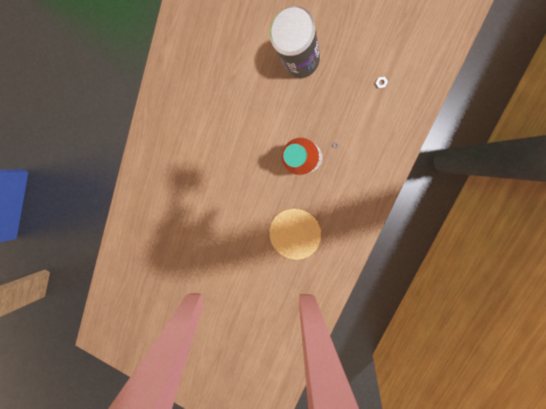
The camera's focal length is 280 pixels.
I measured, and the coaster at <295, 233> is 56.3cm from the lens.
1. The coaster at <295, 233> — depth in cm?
56.3cm
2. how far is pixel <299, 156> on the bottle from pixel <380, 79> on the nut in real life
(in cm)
24.2cm
